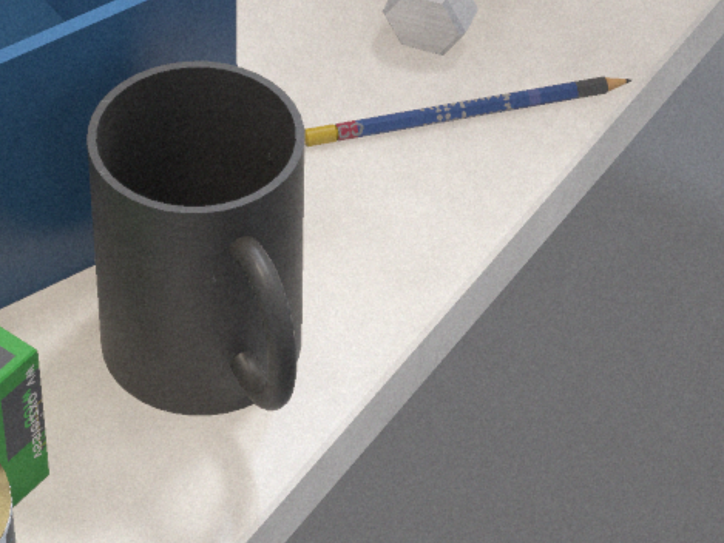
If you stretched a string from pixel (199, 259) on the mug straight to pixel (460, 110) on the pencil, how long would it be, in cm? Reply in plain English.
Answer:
~19.8 centimeters
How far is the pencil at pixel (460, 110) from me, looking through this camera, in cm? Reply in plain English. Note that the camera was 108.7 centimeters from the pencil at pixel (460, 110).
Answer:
108.7 centimeters.
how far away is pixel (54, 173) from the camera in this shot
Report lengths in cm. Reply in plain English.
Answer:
Depth: 98.6 centimeters.
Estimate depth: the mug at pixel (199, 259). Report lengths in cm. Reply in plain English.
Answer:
Depth: 92.4 centimeters.
